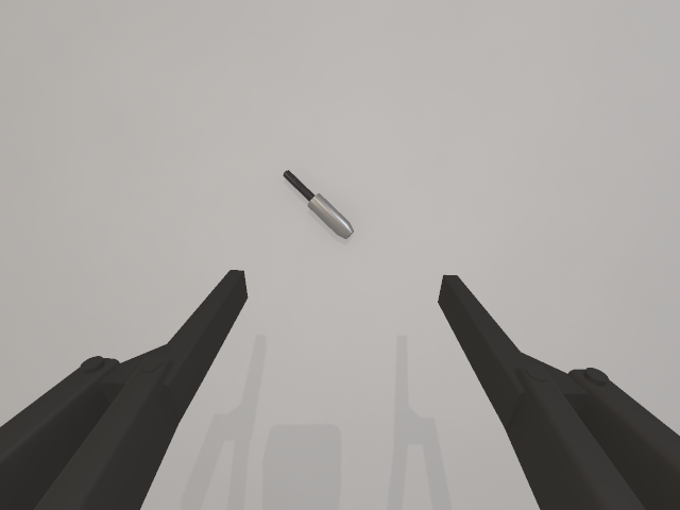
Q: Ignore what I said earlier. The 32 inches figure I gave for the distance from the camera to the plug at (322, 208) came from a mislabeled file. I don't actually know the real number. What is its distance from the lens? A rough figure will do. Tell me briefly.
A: In camera coordinates, the plug at (322, 208) has a depth of 8 inches.
